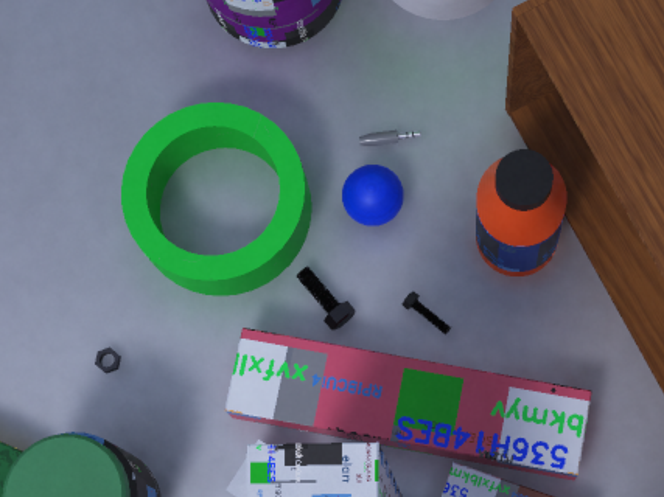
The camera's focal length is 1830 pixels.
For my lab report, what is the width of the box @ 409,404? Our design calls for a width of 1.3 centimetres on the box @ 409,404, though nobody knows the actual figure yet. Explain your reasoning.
Distance ≈ 102.3 cm
Endpoints: (400, 447), (416, 358)
Span in pixels = √((416 − 400)² + (447 − 358)²) = 90 px
Physical span = distance × span in pixels / focal length = 102.3 × 90 / 1830 = 5.0 cm
